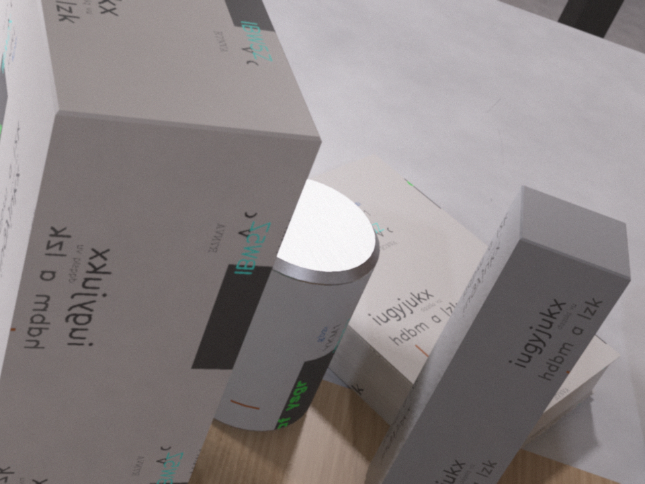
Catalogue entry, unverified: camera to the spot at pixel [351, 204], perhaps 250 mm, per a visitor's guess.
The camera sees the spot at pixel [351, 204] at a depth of 548 mm.
